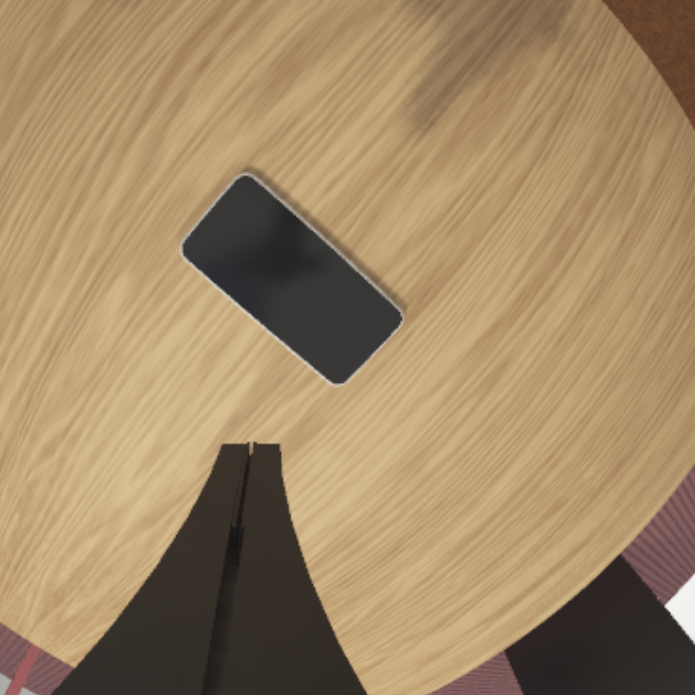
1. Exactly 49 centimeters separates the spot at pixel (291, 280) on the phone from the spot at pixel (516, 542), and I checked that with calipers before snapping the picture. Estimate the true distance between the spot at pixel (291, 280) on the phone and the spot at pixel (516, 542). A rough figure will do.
49 centimeters
